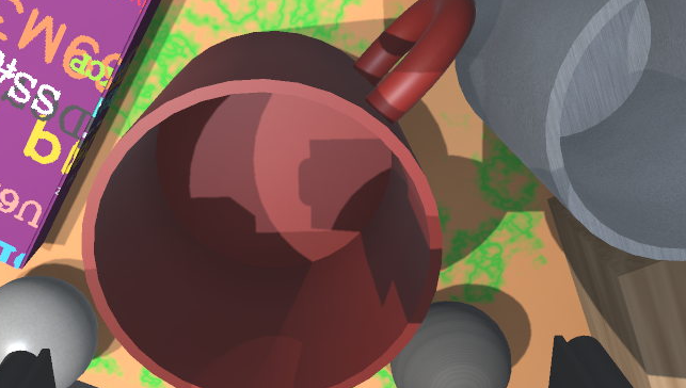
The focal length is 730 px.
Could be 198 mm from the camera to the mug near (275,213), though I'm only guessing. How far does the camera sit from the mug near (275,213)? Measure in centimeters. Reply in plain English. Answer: The mug near (275,213) sits 26.2 cm from the camera.
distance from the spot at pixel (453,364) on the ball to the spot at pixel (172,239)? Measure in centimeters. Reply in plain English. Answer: In the real scene, the spot at pixel (453,364) on the ball and the spot at pixel (172,239) are separated by 10.3 cm, point to point.
